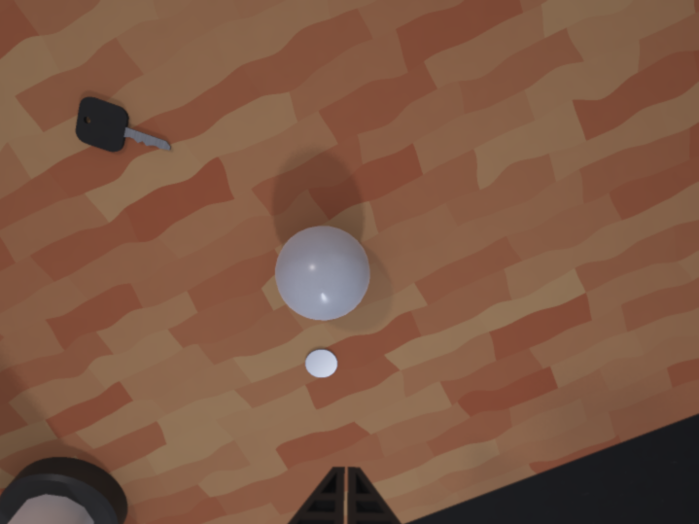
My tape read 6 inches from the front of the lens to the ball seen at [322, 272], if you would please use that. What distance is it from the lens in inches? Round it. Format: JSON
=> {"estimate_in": 6}
